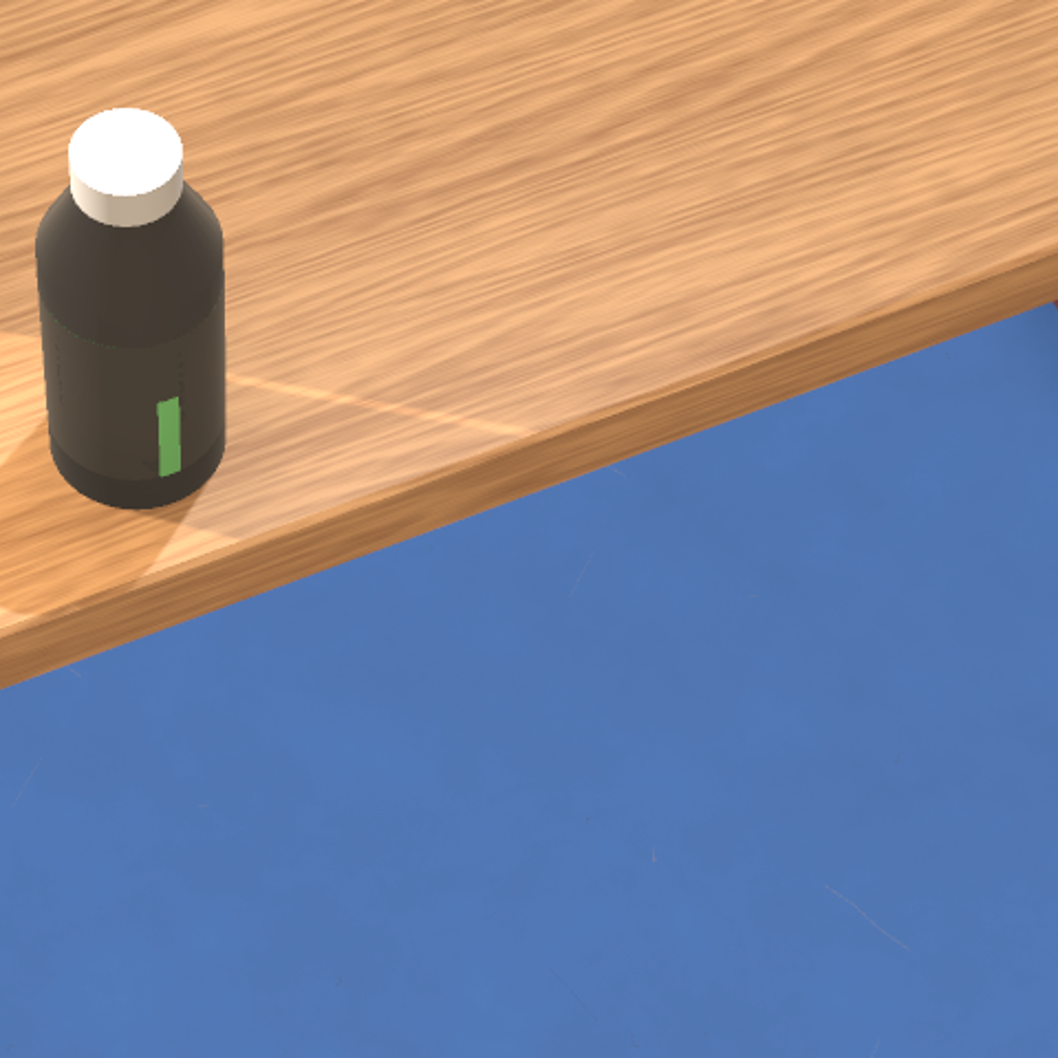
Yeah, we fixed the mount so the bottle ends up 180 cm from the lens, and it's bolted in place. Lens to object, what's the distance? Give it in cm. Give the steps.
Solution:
Distance from the camera = 180.0 cm (your figure)
Answer: 180.0 cm
